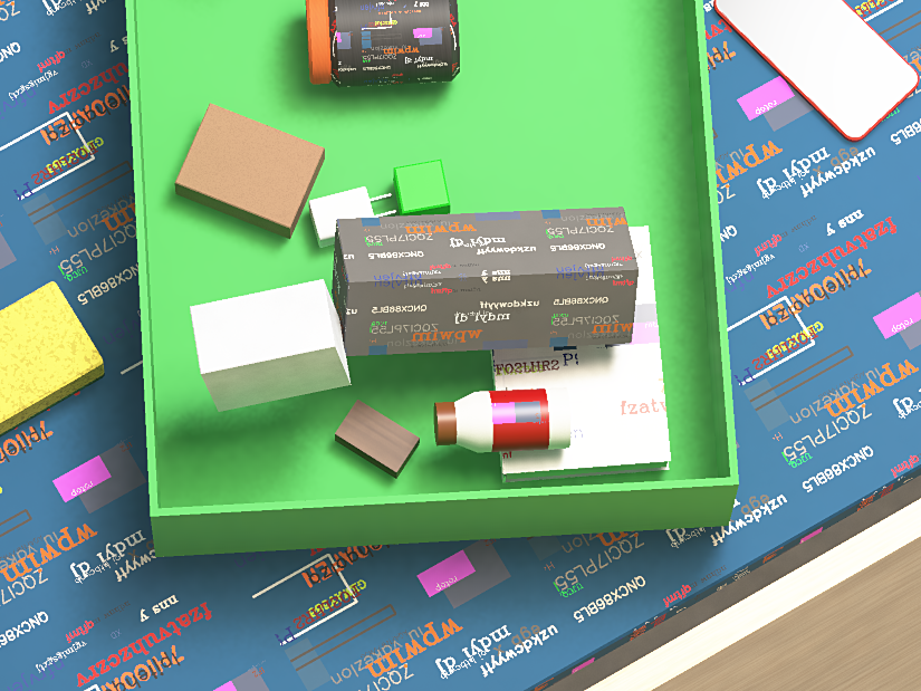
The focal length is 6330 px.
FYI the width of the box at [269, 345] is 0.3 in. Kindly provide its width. I think there's been a mix-up: it looks like 0.3 ft, not 0.3 in.
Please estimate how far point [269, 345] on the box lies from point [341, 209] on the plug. 0.6 ft
